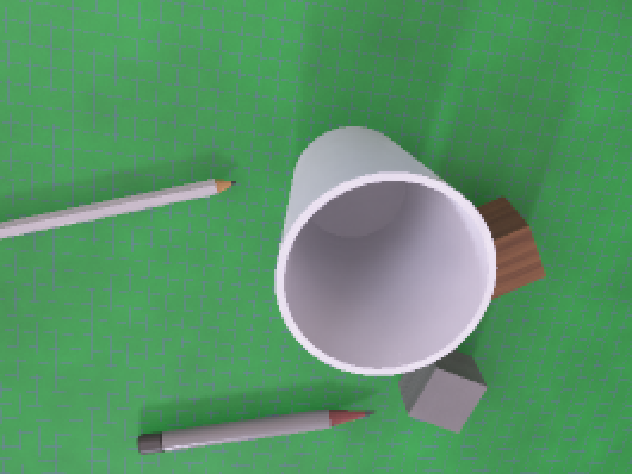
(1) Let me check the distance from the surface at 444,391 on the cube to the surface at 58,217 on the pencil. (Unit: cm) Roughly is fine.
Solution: 20 cm
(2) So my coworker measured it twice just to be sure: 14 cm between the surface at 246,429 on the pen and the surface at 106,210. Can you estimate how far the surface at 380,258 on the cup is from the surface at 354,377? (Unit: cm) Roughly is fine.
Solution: 9 cm
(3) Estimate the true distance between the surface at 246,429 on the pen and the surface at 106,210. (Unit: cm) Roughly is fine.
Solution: 14 cm
